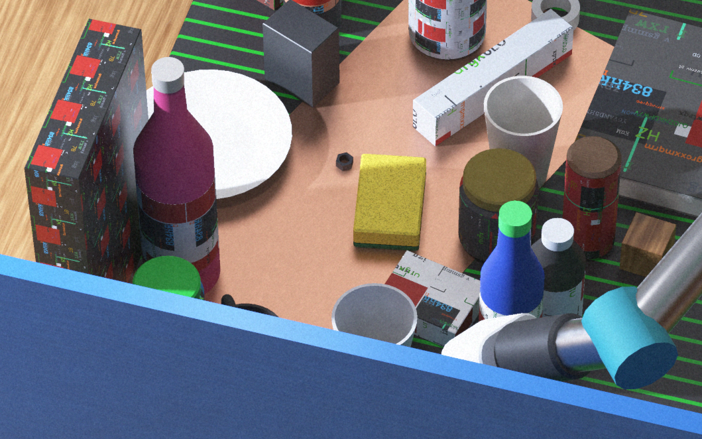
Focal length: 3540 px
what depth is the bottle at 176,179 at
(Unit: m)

3.33

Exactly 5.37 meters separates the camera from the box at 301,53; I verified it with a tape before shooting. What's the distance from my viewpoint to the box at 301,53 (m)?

5.37

